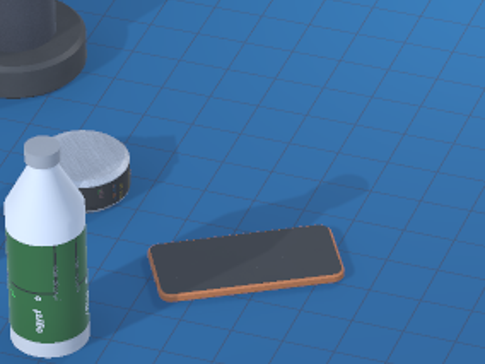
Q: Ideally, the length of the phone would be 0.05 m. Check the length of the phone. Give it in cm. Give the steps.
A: Distance from the camera ≈ 477.5 cm
Edge pixels: (154, 274), (337, 252)
Size in pixels = √((337 - 154)² + (274 - 252)²) = 184 px
Focal length ≈ 5580 px
Real size = distance from the camera · size in pixels / focal length = 477.5 · 184 / 5580 = 15.7 cm
